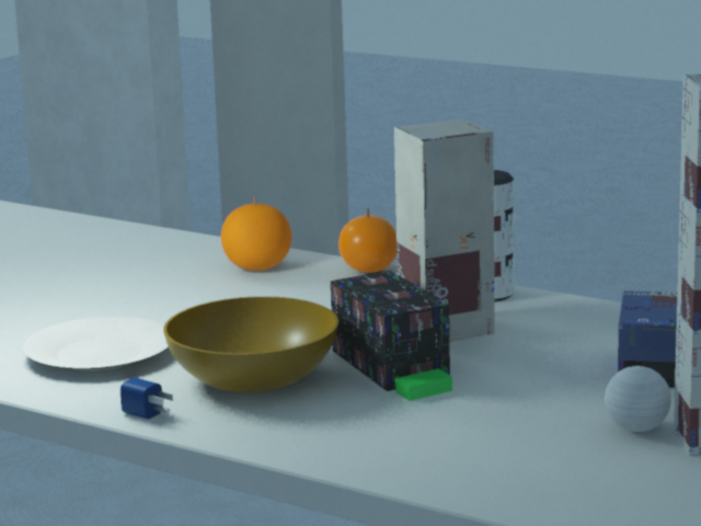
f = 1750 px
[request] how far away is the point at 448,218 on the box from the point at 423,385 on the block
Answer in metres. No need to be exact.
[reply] Just about 0.2 meters.
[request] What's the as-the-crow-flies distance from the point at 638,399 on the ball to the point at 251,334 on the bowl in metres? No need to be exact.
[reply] Close to 0.4 meters.
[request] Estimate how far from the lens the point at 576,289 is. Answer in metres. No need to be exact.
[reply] 4.1 meters.
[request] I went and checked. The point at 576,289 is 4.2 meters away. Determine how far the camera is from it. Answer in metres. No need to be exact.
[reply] The answer is 4.2 meters.
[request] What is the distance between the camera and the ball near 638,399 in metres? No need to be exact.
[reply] 1.5 meters from the camera.
